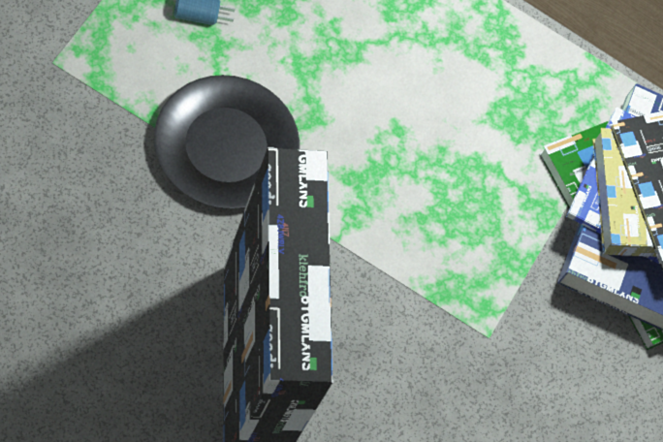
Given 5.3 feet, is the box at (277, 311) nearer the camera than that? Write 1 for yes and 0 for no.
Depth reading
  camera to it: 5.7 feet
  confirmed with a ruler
0
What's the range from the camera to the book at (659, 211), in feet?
6.9 feet
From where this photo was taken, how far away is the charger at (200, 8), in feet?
7.2 feet
